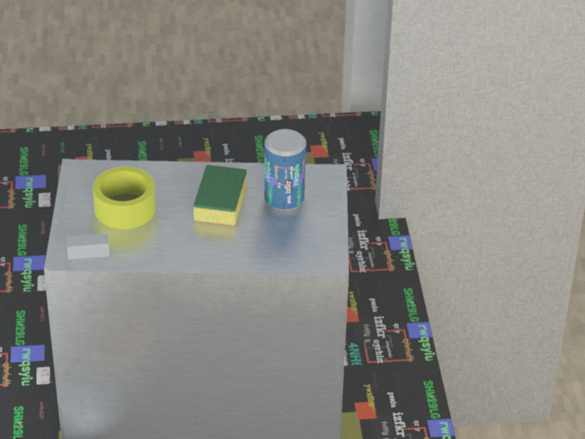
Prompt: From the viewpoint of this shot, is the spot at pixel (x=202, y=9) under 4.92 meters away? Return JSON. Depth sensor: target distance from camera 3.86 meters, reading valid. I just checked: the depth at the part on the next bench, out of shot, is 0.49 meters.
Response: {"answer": true}

